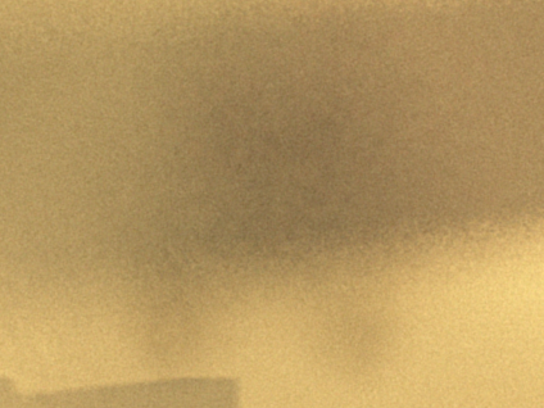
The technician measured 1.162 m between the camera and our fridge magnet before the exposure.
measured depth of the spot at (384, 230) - 0.094 m
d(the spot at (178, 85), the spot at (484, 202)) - 0.061 m
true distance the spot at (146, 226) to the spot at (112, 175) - 0.012 m
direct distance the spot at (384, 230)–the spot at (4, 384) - 0.085 m
